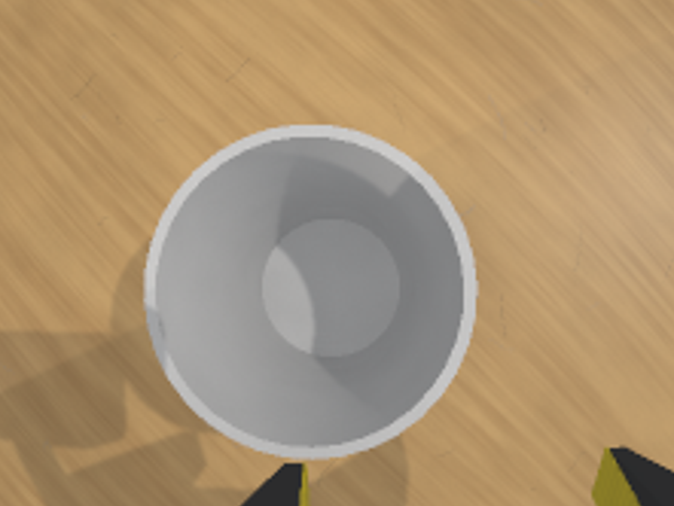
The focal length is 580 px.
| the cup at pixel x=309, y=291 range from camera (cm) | 20.3 |
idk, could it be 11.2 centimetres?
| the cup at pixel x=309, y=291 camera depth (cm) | 20.3 |
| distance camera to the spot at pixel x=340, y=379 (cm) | 17.5 |
